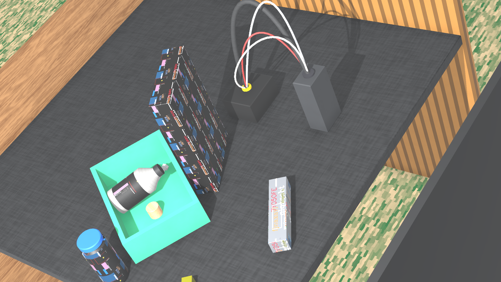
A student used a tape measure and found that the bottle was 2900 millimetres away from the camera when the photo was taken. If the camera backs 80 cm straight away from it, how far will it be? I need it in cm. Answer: 370
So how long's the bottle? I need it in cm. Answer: 20
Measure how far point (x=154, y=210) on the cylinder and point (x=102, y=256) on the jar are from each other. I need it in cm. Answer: 28
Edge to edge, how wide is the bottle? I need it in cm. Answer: 9
